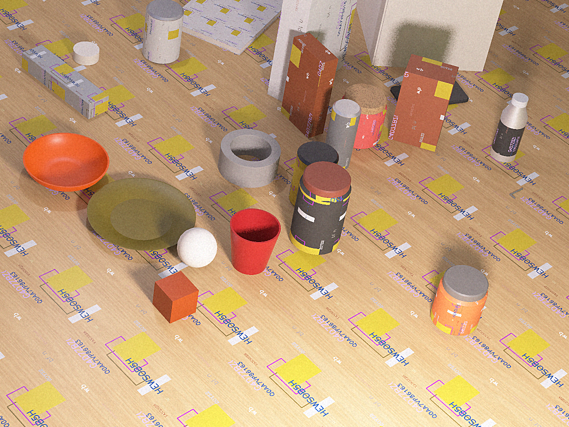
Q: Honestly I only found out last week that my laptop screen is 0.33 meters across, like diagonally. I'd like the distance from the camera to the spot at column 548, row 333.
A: 2.27 meters, roughly.
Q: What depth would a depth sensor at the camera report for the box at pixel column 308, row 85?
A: I'd say 2.51 meters.
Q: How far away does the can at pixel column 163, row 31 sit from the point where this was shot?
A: Its depth is about 2.62 meters.
